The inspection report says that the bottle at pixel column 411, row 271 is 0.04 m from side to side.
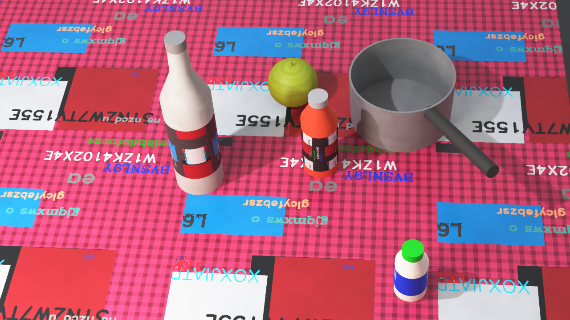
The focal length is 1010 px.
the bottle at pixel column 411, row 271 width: 0.04 m.
